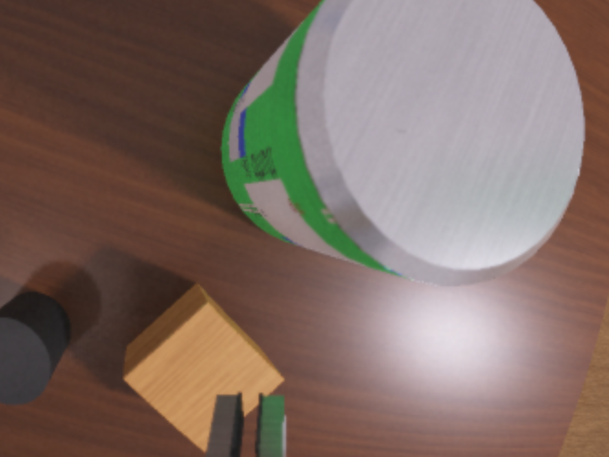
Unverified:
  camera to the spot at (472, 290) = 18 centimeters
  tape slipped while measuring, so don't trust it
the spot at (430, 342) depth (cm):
22.5
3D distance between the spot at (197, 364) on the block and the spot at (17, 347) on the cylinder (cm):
5.6
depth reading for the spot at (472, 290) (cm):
23
